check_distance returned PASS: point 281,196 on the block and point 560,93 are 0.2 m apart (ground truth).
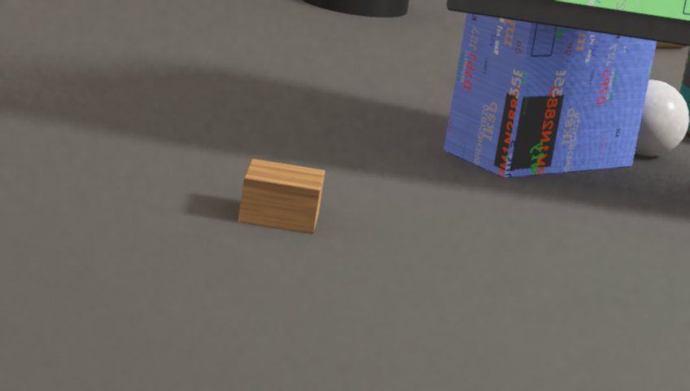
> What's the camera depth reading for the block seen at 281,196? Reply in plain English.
That's 0.818 m.
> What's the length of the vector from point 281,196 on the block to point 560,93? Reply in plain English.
0.2 m, as you mentioned.
